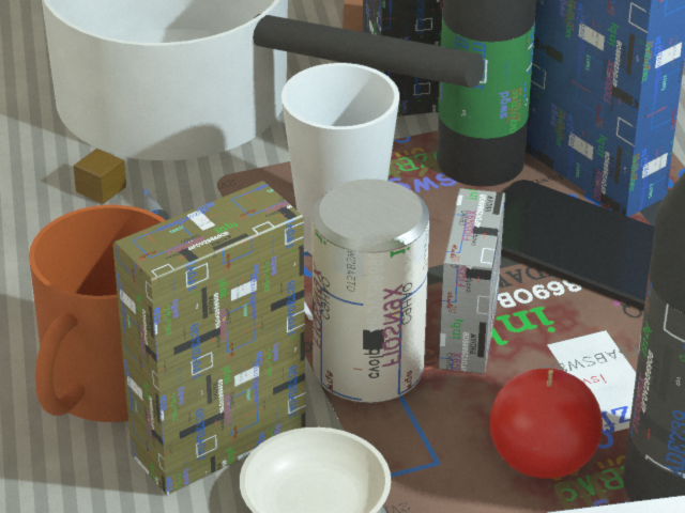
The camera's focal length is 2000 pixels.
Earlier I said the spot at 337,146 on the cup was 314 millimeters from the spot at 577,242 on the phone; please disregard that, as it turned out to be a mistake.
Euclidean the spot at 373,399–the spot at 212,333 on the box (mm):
139
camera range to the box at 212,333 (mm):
1070
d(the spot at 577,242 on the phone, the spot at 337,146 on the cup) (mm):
179
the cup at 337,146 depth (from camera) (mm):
1213
